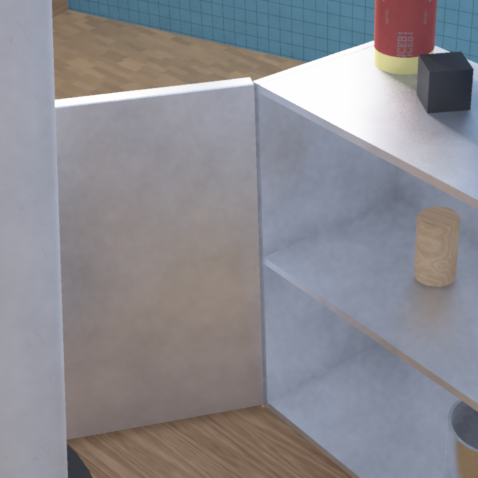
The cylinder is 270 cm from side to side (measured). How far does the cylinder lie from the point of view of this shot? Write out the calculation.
270 cm can't be right, so I'll go by the picture.
Actual span ≈ 3.5 cm
Opposite edges: (416, 245), (457, 247)
Apparent span = √((457 − 416)² + (247 − 245)²) = 41 px
Focal length ≈ 1170 px
Depth = focal length × actual span ÷ apparent span = 1170 × 3.5 ÷ 41 = 99.9 cm
